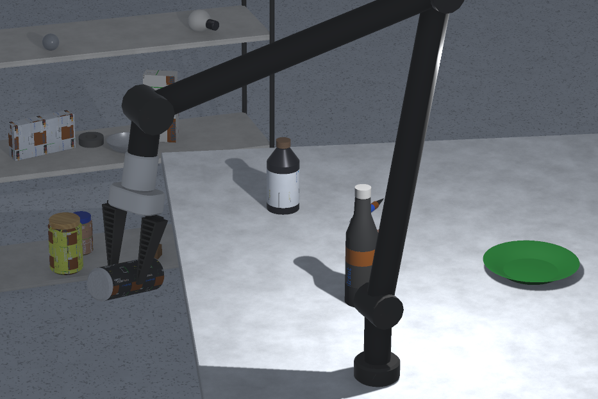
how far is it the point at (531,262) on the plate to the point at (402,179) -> About 0.65m
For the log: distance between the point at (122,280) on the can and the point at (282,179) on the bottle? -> About 0.99m
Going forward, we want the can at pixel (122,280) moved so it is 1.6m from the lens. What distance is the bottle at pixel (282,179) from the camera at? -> About 4.11m
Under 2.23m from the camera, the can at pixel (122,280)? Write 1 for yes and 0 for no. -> 0
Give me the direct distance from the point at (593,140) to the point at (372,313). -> About 1.25m
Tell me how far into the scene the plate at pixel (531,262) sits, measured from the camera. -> About 3.94m
